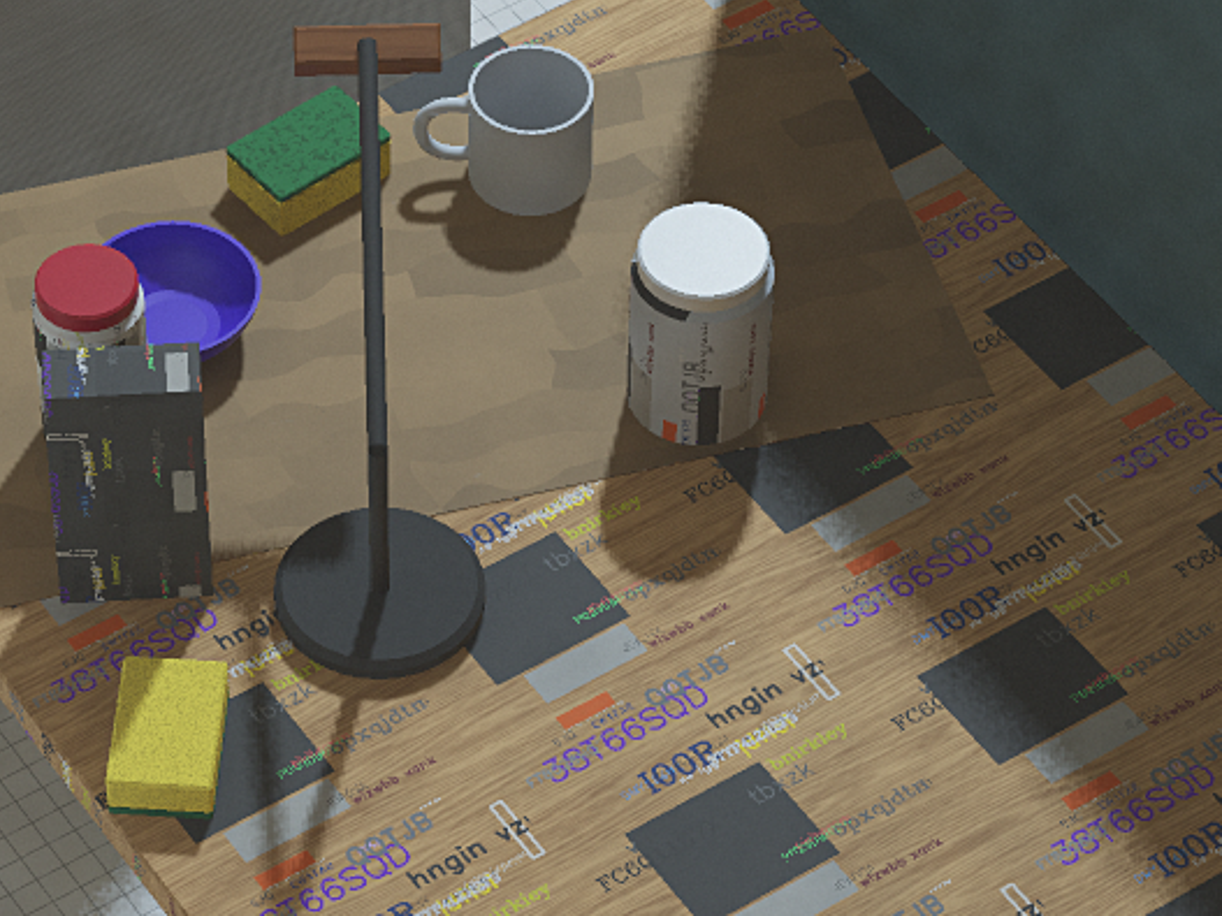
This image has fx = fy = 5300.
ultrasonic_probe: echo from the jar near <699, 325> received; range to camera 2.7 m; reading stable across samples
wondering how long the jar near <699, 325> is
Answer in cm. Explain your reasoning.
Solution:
Depth ≈ 270.0 cm (given)
Edge pixels: (693, 444), (706, 206)
Size in the image = √((706 - 693)² + (444 - 206)²) = 238 px
Physical size = depth × size in the image / focal length = 270.0 × 238 / 5300 = 12.1 cm
